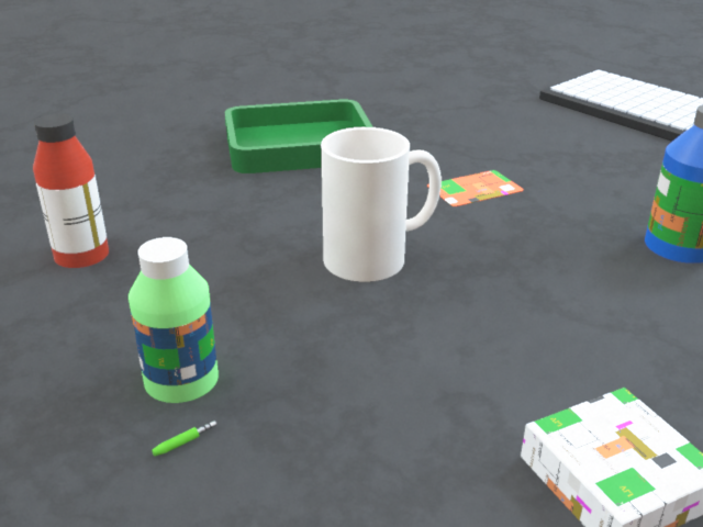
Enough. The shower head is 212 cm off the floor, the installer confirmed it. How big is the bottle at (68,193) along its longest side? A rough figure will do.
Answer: 13 cm.
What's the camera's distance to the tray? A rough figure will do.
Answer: 93 cm.
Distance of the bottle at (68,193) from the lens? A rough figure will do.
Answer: 63 cm.
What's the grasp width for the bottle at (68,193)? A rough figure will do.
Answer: 5 cm.
